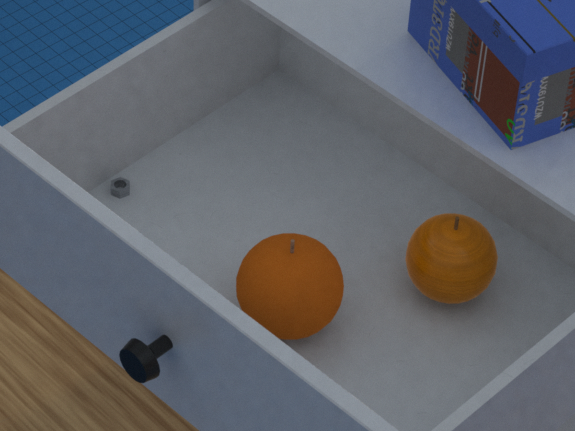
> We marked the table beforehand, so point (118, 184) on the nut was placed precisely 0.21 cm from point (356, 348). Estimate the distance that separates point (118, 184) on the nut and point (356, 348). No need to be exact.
It looks closer to 0.21 meters, so I'd double-check that 0.21 cm.
